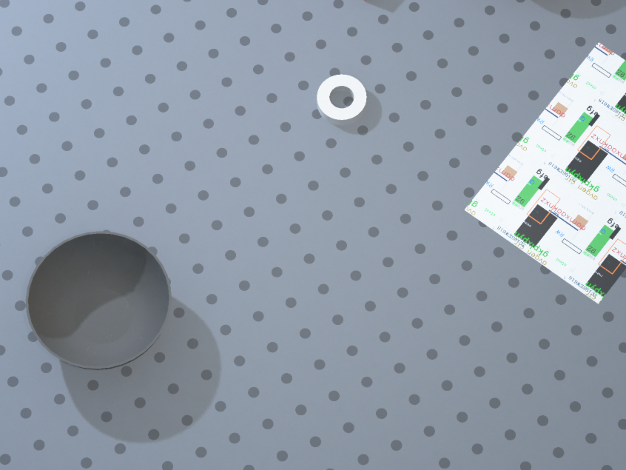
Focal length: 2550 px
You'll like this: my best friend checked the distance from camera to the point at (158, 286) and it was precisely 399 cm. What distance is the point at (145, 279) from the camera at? 401 cm
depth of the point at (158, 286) 399 cm
